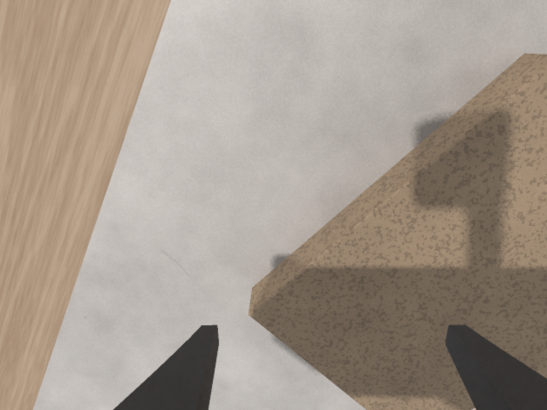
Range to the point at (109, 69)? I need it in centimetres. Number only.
18.1

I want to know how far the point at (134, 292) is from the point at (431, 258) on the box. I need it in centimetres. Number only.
16.3

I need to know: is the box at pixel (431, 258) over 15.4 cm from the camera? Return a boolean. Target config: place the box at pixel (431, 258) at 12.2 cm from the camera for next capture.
True

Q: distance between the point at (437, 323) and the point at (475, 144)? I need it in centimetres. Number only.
9.1

